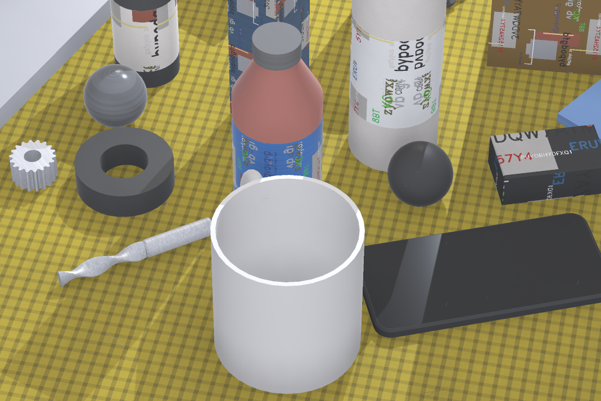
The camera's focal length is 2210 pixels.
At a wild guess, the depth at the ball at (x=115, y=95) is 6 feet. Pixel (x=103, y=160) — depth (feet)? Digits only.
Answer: 5
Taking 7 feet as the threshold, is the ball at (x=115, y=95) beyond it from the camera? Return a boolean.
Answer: false
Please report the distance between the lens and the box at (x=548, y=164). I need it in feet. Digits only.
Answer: 5
